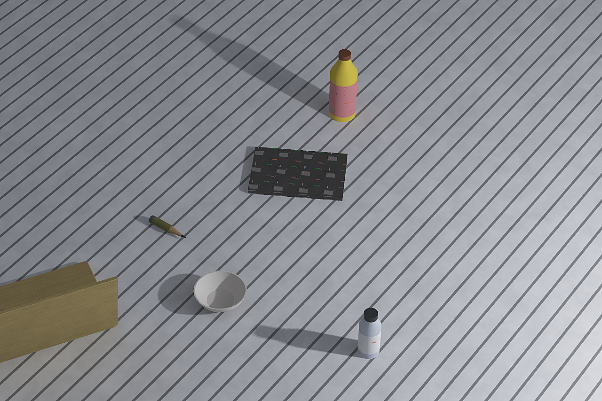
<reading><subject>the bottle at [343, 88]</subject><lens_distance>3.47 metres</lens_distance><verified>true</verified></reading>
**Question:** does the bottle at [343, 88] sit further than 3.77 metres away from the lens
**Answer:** no

